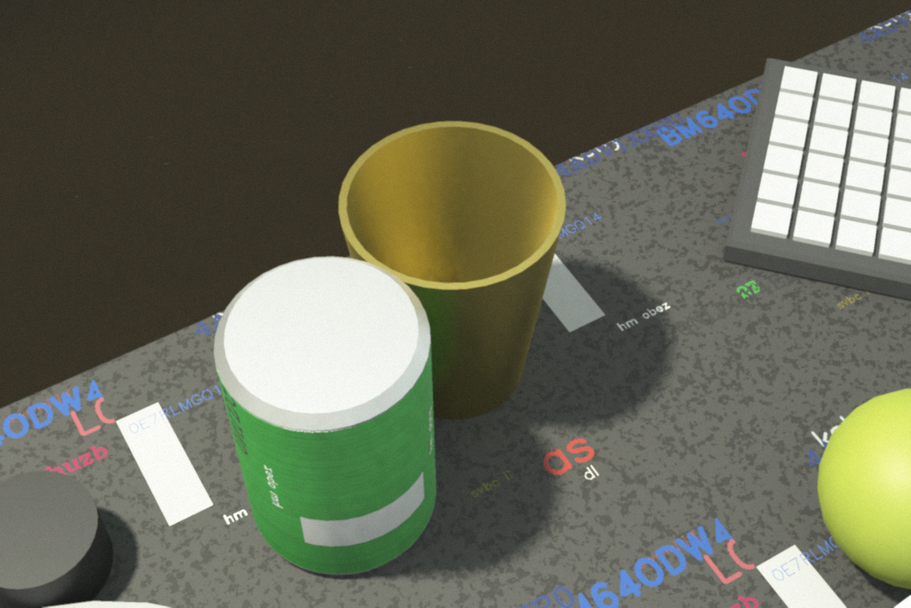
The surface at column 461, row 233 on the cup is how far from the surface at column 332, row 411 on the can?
0.151 m
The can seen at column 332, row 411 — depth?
0.443 m
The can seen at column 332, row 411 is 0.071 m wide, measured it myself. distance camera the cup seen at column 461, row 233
0.572 m
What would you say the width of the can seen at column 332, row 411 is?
0.071 m
